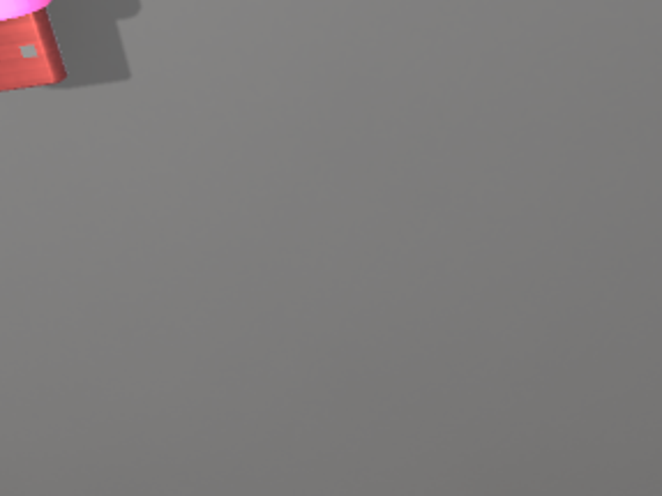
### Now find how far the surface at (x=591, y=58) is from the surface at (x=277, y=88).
Approx. 3cm

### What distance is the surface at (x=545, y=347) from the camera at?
Approx. 11cm

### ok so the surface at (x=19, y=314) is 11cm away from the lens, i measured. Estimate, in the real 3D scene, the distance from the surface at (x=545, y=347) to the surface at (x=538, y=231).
Approx. 2cm

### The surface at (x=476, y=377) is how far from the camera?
Approx. 12cm

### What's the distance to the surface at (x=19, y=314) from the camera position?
11cm

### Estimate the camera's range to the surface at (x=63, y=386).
Approx. 12cm

